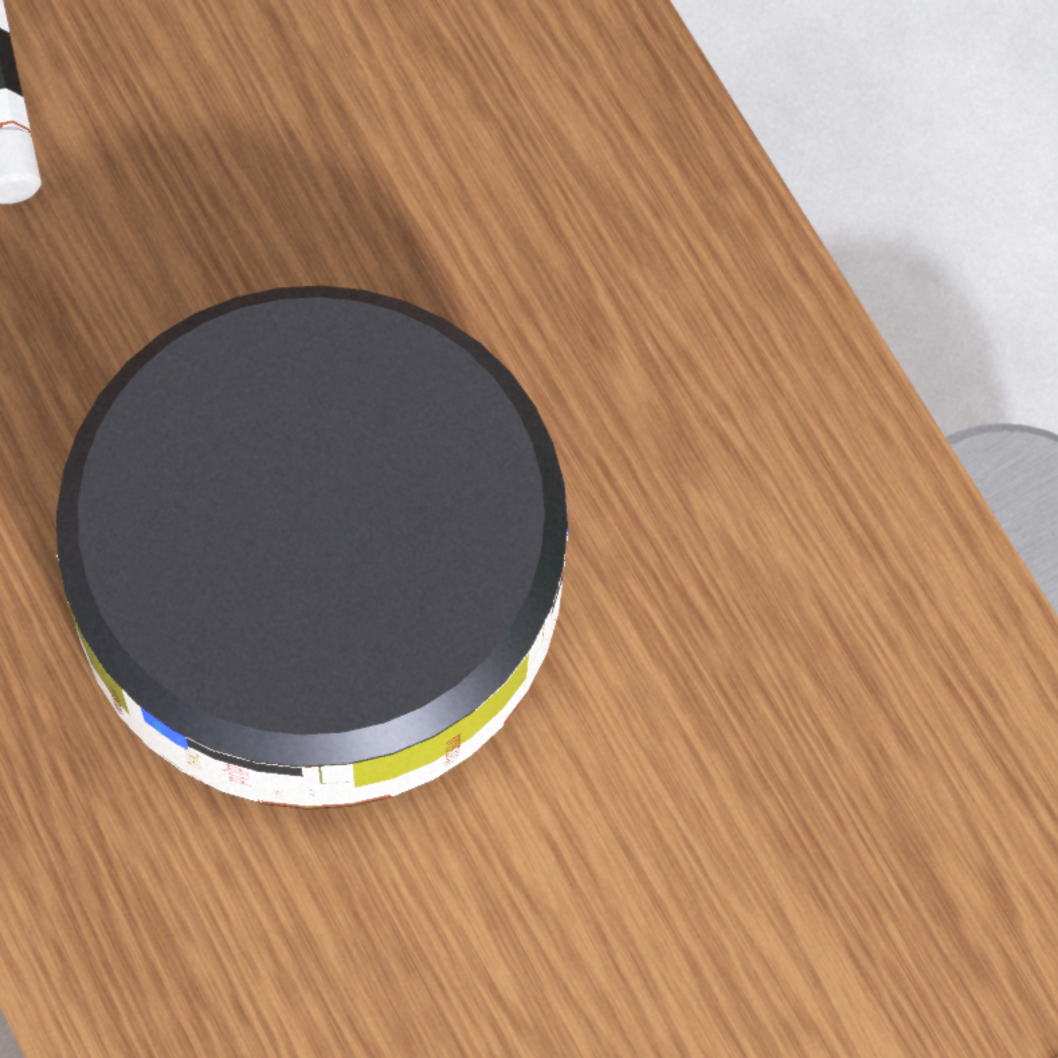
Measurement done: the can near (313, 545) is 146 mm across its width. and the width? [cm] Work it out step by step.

Real size = 14.6 cm (as stated)
There's nothing to calculate: the width is 14.6 cm.
